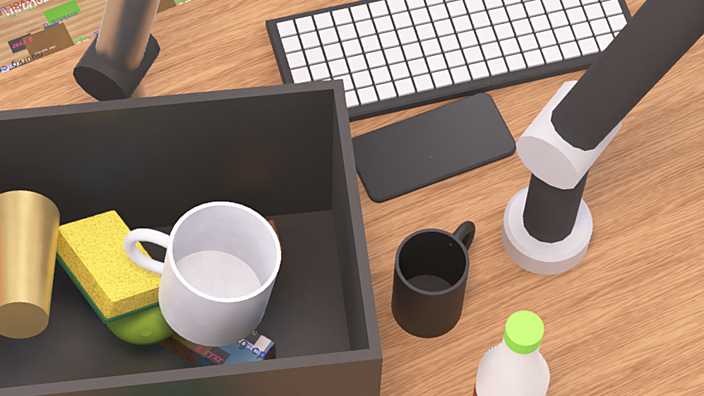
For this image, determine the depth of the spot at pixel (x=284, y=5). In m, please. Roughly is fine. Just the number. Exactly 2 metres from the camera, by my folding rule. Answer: 2
